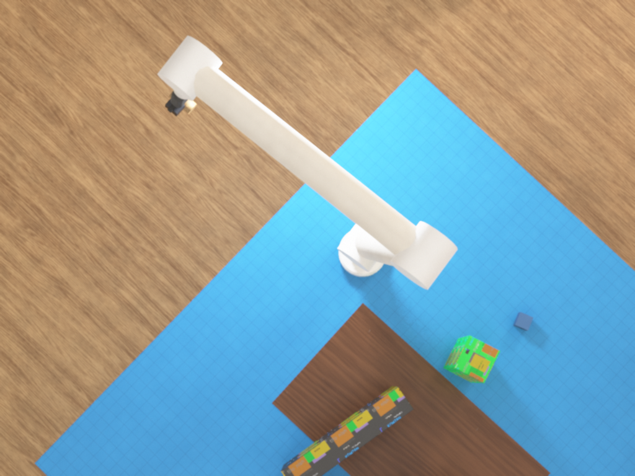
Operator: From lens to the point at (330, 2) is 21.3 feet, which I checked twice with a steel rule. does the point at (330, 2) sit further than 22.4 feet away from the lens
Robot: no
